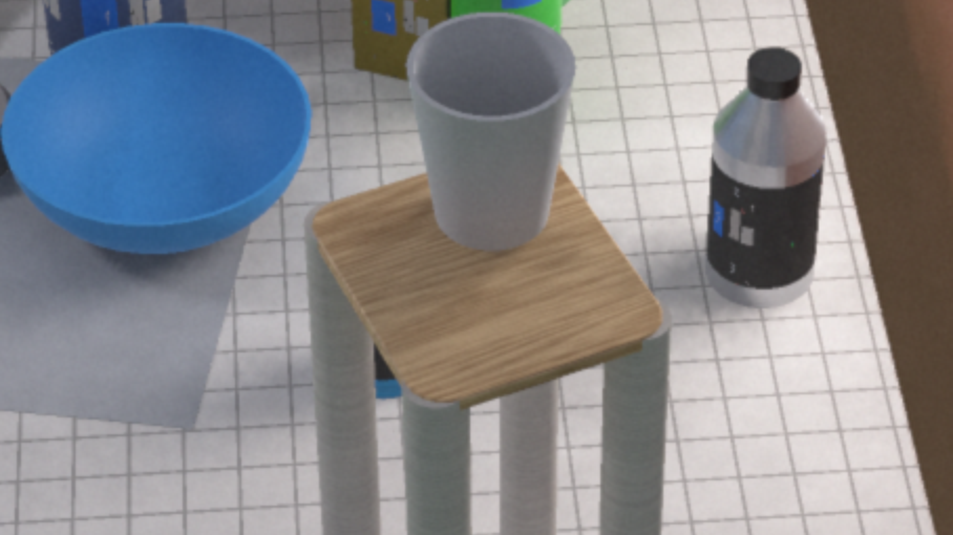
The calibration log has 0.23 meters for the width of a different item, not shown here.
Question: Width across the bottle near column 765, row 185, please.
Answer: Something like 0.06 meters.

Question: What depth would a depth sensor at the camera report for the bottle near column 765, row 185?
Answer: Somewhere near 1.77 meters.

